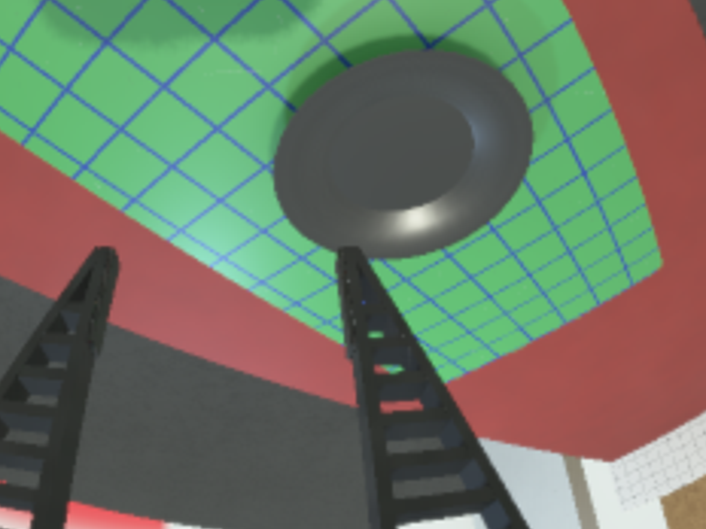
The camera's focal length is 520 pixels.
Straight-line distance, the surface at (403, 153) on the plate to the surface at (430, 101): 4cm.
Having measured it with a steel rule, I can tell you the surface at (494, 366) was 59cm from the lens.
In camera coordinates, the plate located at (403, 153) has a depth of 32.1cm.
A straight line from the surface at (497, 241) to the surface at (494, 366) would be 23.1cm long.
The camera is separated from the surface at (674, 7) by 26.5cm.
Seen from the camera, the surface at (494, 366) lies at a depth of 59cm.
